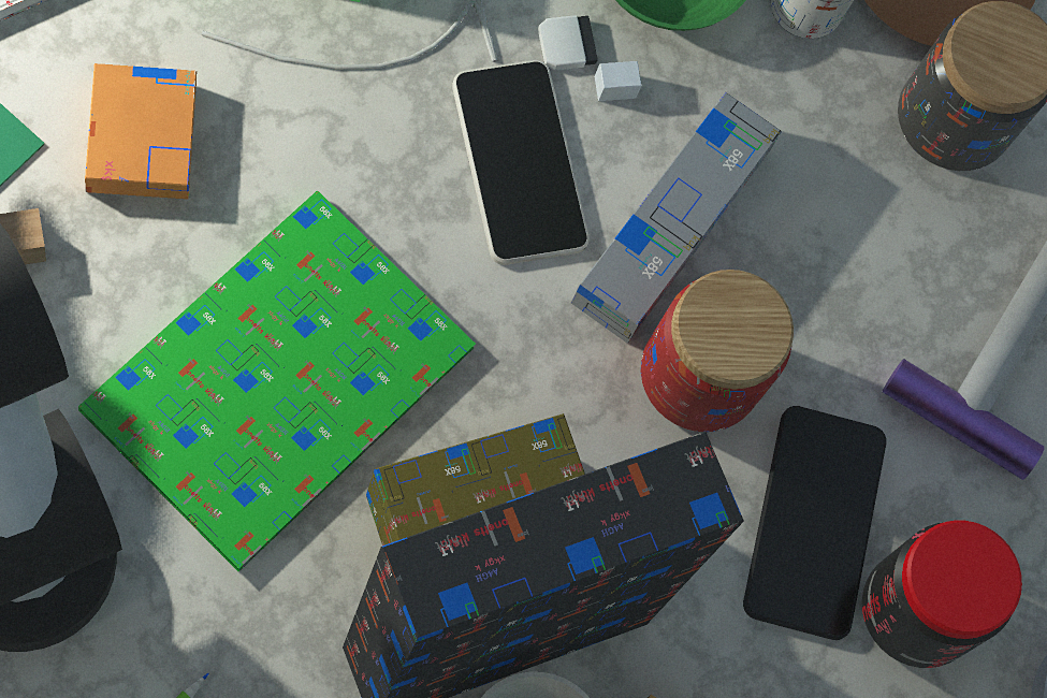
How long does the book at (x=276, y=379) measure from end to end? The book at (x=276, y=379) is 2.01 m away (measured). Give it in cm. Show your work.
Depth ≈ 201.0 cm (your figure)
Opposite edges: (158, 489), (394, 265)
Span in pixels = sqrt((394 - 158)^2 + (489 - 265)^2) = 325 px
Focal length ≈ 2560 px
Physical span = depth * span in pixels / focal length = 201.0 * 325 / 2560 = 25.5 cm
